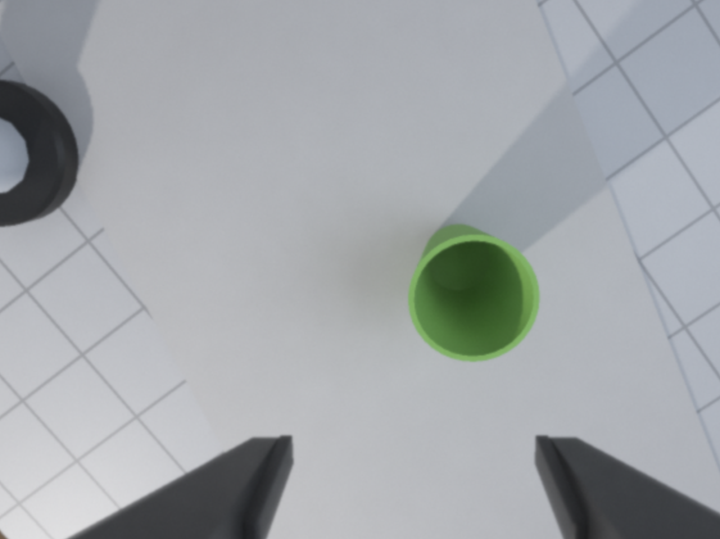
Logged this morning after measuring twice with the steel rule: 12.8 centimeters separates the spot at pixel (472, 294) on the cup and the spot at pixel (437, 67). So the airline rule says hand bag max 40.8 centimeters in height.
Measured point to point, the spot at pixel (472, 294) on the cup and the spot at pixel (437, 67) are 12.8 centimeters apart.
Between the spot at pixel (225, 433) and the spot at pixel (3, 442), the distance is 14.2 centimeters.
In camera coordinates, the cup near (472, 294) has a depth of 37.1 centimeters.
